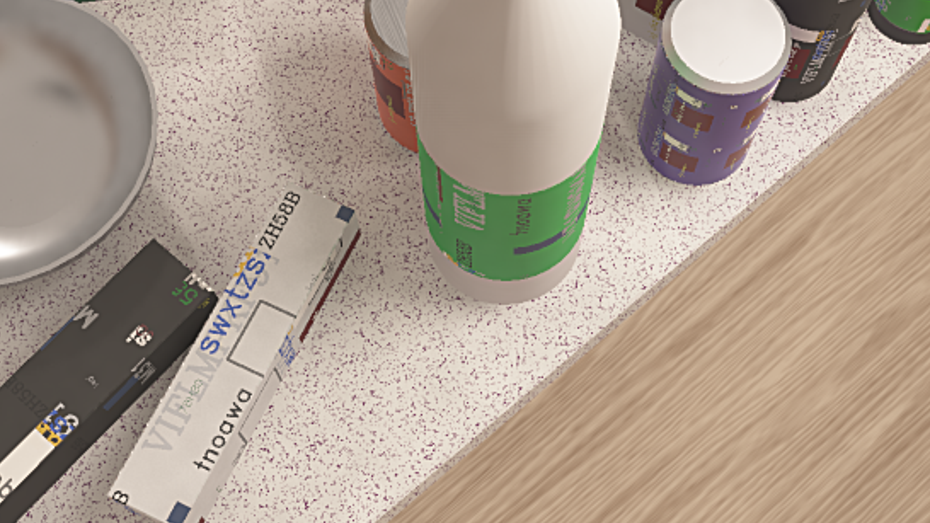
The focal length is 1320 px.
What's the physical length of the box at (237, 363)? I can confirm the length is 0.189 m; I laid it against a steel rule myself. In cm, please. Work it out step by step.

Real size ≈ 18.9 cm (given)
There's nothing to calculate: the length is 18.9 cm.
